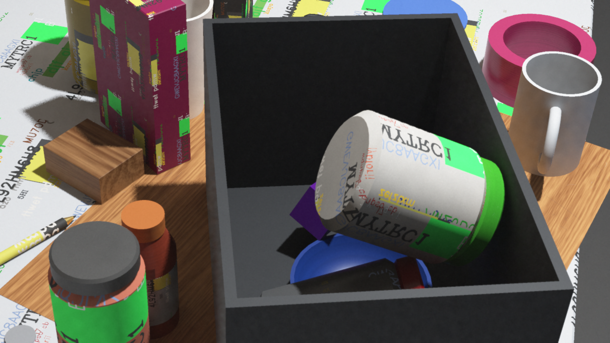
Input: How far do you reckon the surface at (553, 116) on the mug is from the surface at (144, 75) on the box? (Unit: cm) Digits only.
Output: 34
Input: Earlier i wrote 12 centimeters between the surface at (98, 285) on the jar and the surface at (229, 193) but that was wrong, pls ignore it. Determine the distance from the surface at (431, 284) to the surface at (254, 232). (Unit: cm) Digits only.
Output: 16
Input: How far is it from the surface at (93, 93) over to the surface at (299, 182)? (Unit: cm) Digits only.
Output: 24
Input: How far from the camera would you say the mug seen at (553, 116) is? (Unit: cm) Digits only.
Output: 90
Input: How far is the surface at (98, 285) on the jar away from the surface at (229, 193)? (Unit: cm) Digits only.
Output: 26
